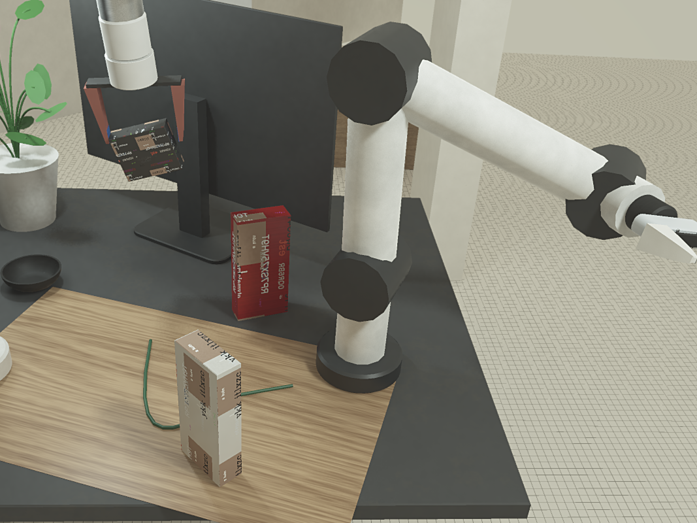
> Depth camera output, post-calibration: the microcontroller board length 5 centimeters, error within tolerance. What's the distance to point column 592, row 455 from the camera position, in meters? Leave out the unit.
1.959
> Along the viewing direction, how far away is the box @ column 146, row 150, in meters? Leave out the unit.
1.104
